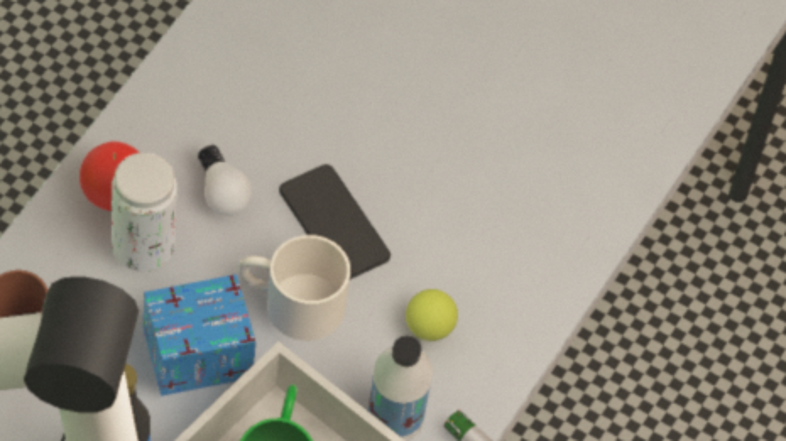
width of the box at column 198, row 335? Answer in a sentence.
I'd estimate 11 centimetres.
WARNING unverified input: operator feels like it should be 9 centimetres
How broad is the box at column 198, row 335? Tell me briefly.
Something like 11 centimetres.
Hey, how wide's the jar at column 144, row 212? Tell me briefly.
Around 7 centimetres, I'd say.
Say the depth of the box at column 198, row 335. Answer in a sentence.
Its depth is about 324 centimetres.
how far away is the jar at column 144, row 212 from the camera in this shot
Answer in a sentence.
I'd say 326 centimetres.
